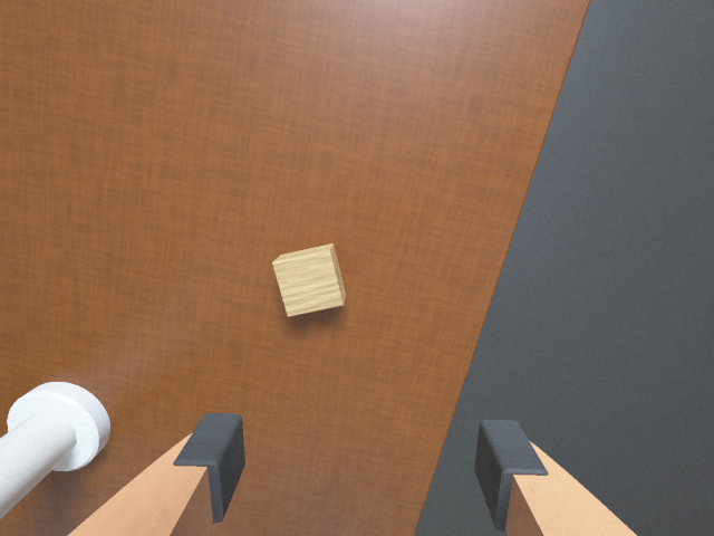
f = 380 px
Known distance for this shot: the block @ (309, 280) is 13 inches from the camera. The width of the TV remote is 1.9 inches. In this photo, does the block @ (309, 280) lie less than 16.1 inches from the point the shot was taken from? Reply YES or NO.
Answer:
YES
